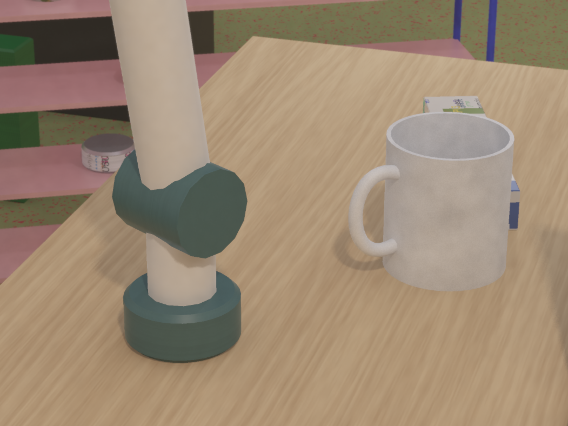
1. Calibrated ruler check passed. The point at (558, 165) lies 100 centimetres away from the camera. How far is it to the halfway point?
That comes to 50 centimetres.
